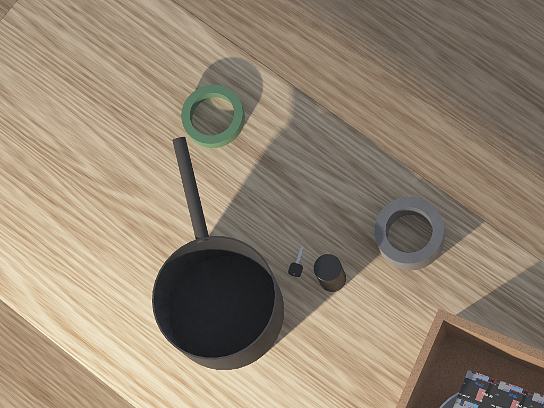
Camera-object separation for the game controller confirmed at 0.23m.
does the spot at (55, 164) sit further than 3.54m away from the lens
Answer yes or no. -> no
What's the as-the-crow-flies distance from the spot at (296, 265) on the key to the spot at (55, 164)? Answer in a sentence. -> I'd say 0.46m.
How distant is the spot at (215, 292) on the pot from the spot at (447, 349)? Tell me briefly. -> Just about 0.39m.
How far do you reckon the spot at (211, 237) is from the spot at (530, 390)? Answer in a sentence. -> That's roughly 0.56m.
